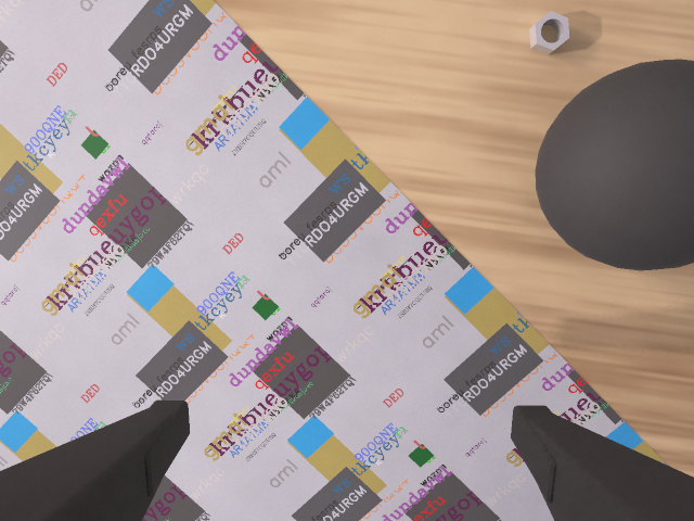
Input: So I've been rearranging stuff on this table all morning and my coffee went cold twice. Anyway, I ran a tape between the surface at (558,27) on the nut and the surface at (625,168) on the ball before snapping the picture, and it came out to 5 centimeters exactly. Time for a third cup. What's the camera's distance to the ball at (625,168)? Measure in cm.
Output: approximately 7.9 centimeters
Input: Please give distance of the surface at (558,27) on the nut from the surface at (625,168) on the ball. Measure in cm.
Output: 5 centimeters
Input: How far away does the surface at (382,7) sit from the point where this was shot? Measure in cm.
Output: approximately 11.2 centimeters
